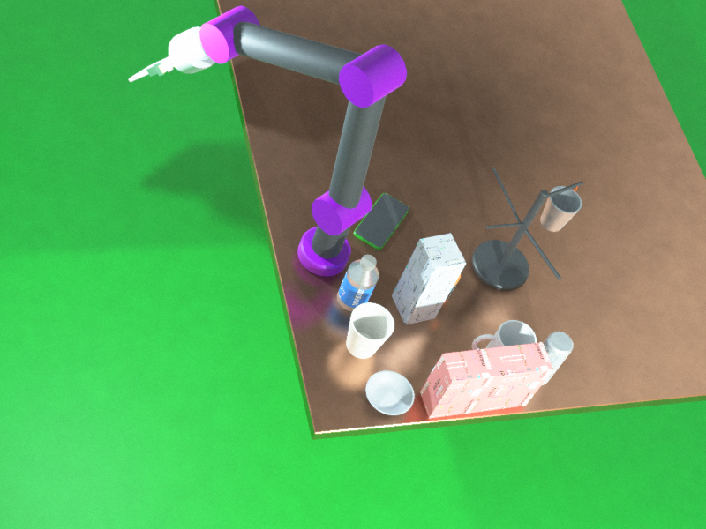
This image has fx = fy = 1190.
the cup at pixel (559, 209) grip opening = 0.2ft
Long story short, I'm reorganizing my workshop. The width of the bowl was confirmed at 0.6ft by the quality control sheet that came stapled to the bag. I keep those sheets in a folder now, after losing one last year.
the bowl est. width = 0.6ft
